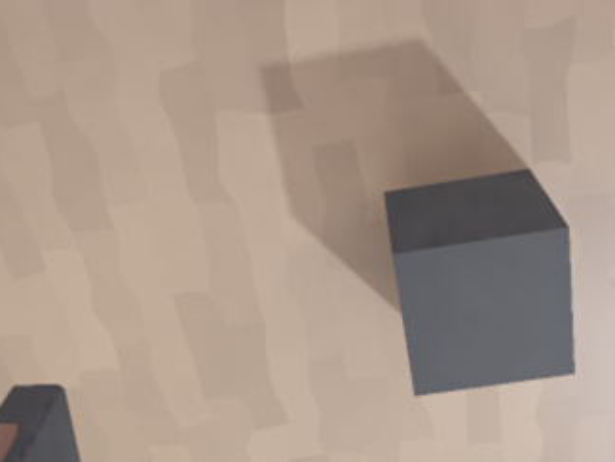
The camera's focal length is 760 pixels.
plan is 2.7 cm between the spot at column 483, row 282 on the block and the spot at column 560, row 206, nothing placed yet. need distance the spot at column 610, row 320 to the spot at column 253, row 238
Looks like 7.8 cm.

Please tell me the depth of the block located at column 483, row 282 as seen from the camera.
It's roughly 12.4 cm from the lens.

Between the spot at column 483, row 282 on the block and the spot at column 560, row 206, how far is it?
Around 3.5 cm, point to point.

